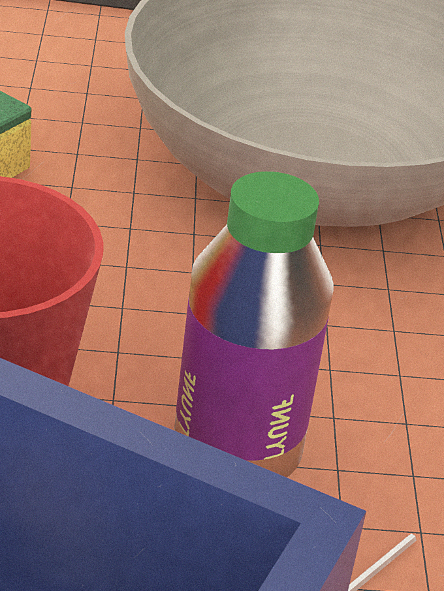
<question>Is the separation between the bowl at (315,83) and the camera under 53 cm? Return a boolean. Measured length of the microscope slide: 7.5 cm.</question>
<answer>False</answer>
